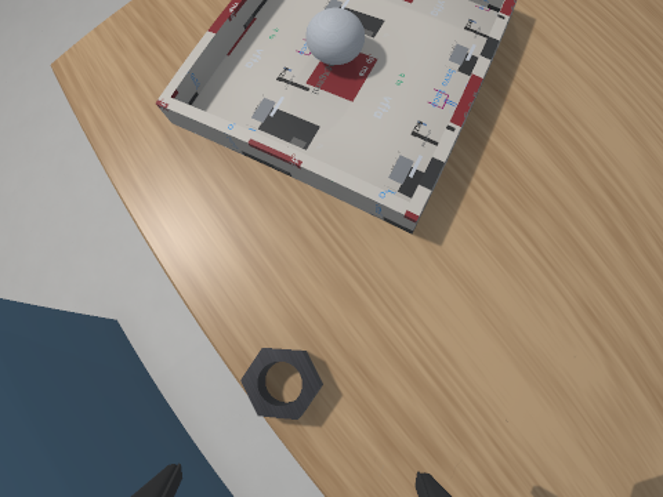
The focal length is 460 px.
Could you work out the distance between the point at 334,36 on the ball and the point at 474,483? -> roughly 286 mm
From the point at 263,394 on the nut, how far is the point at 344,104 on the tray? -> roughly 190 mm
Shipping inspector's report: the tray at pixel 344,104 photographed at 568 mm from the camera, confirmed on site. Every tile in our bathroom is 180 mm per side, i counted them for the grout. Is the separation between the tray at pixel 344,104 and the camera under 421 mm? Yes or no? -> no
